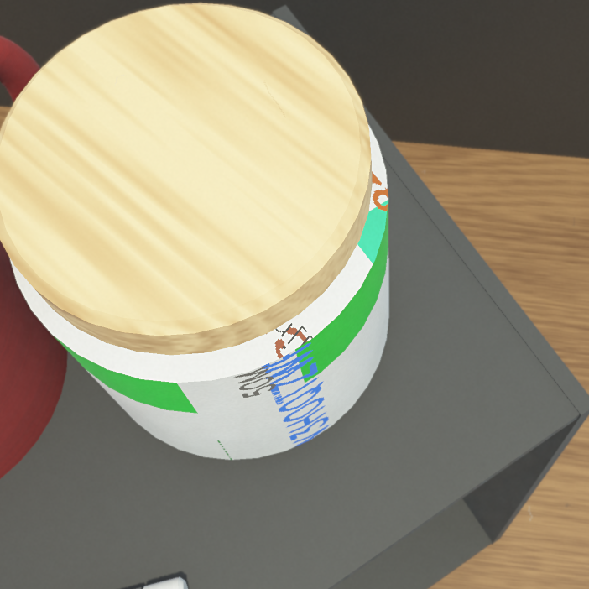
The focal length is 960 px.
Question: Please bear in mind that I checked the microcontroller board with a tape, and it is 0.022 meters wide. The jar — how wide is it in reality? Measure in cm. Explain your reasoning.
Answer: Distance: about 19.6 cm
Endpoints: (28, 302), (383, 163)
Span in pixels = sqrt((383 - 28)^2 + (302 - 163)^2) = 381 px
Actual span = distance * span in pixels / focal length = 19.6 * 381 / 960 = 7.8 cm
